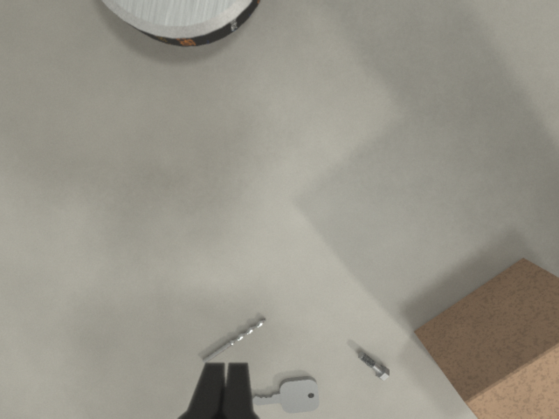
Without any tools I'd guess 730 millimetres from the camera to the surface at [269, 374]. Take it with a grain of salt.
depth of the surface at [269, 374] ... 254 millimetres
